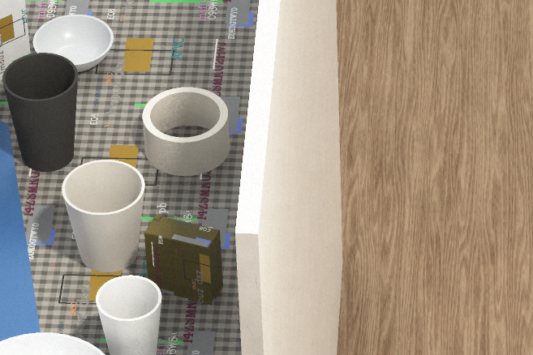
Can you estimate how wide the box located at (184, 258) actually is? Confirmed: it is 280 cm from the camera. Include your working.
Distance from the camera: about 280.0 cm (given)
Edge pixels: (146, 250), (221, 269)
Span in the image = sqrt((221 - 146)^2 + (269 - 250)^2) = 77 px
Focal length: about 3220 px
Physical span = distance from the camera * span in the image / focal length = 280.0 * 77 / 3220 = 6.7 cm
